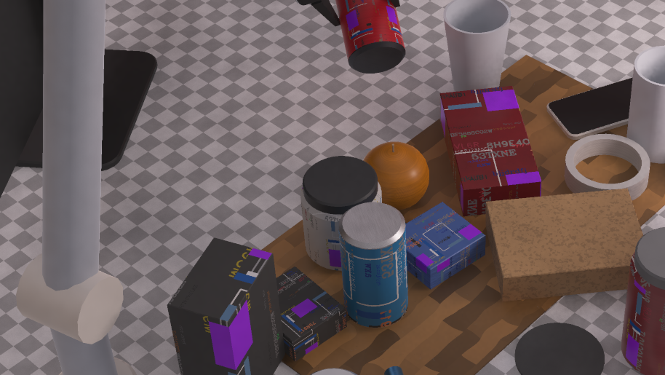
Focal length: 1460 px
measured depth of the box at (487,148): 163 cm.
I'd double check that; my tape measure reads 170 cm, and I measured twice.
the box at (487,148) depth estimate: 170 cm.
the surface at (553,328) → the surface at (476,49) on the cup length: 39 cm.
